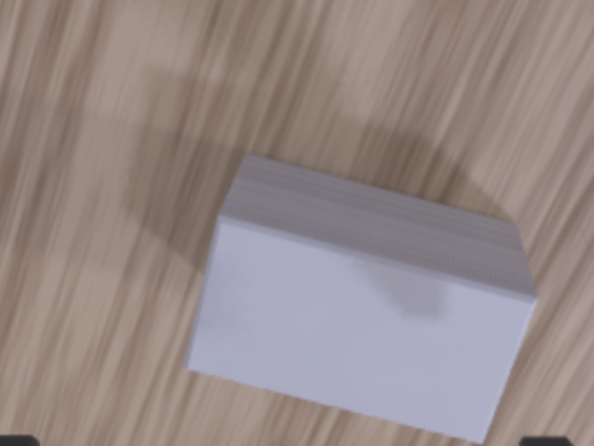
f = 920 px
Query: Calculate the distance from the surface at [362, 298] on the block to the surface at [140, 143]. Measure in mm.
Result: 57 millimetres
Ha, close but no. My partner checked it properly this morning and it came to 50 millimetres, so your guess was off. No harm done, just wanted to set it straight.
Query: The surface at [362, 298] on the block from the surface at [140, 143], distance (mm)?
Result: 50 millimetres
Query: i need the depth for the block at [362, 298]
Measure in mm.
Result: 134 millimetres
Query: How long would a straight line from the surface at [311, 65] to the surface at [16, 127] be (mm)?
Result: 52 millimetres
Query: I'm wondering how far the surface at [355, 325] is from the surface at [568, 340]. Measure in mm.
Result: 50 millimetres
